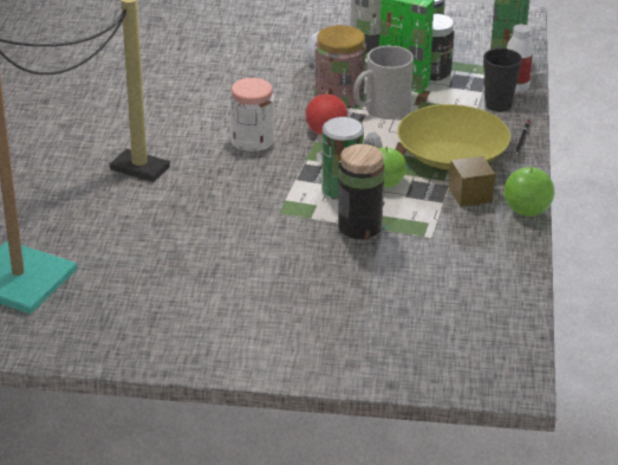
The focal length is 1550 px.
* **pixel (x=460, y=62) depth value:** 9 feet
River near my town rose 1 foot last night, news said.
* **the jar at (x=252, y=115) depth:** 8 feet
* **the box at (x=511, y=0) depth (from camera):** 9 feet
